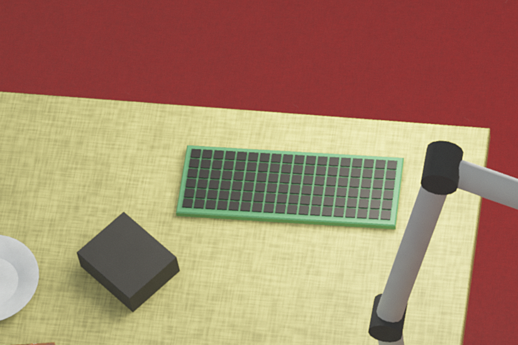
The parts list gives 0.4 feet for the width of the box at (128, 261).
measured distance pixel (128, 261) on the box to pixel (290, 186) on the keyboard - 0.9 feet
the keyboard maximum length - 1.1 feet
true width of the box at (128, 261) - 0.4 feet
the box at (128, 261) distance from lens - 14.3 feet
